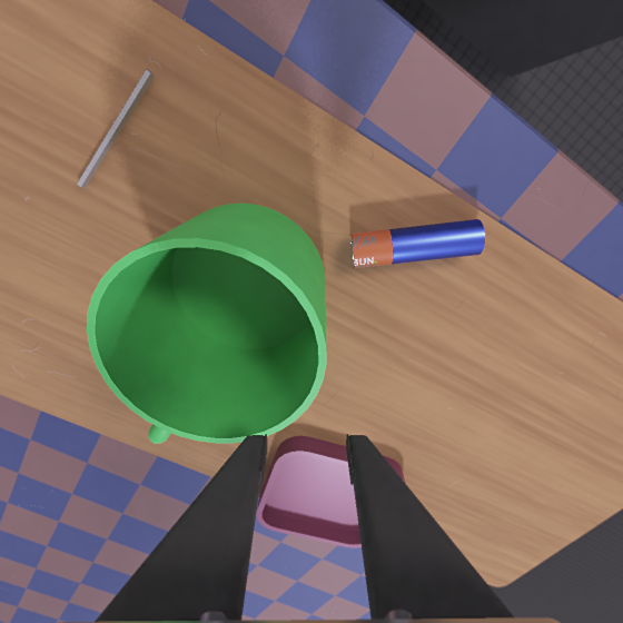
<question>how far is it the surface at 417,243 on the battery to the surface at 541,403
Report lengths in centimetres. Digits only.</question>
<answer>15.4</answer>
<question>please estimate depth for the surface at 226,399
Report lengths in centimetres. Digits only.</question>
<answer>17.5</answer>
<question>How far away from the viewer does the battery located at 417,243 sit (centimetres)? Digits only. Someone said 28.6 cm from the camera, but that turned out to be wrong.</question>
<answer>17.2</answer>
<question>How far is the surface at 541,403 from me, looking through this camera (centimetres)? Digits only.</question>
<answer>23.4</answer>
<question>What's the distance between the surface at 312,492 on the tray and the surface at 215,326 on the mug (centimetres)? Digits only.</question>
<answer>16.1</answer>
